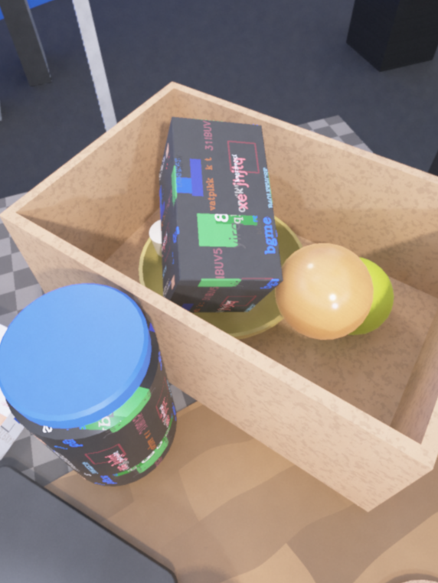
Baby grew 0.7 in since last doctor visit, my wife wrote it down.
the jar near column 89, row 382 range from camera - 8.7 in.
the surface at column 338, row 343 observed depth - 14.8 in.
